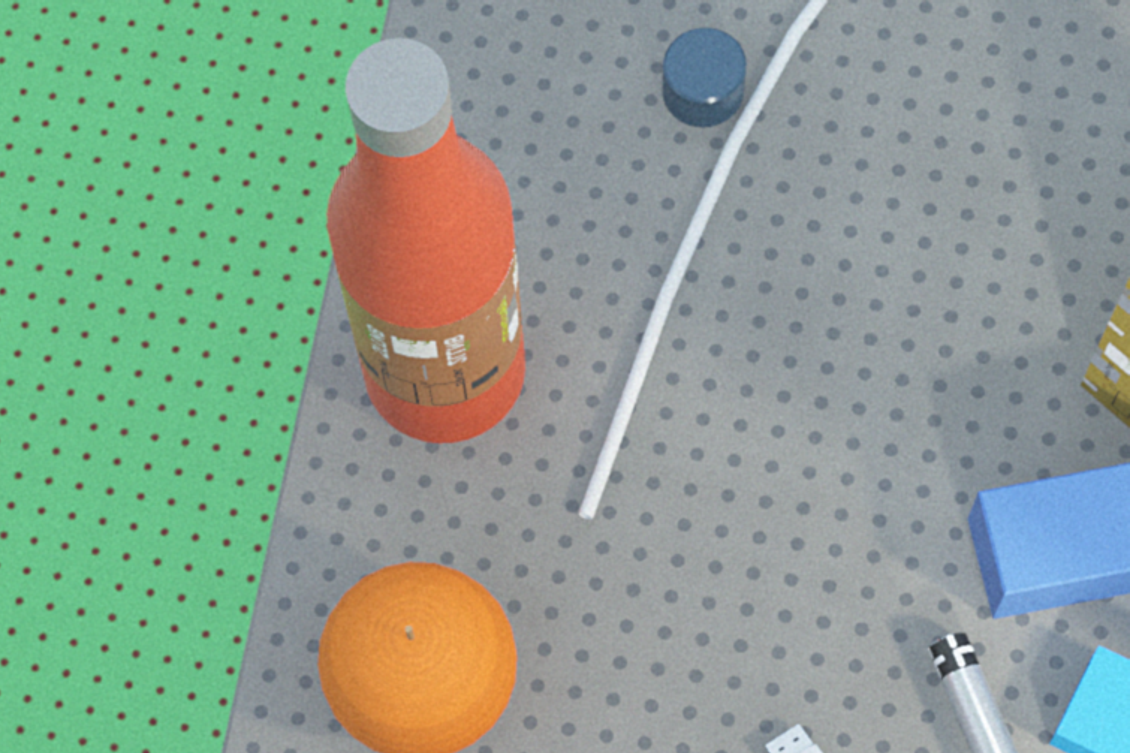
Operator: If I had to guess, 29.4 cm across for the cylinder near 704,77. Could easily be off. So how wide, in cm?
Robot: 3 cm.
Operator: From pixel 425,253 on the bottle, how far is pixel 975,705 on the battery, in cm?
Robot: 25.8 cm.
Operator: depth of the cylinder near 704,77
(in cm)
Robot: 102.8 cm.
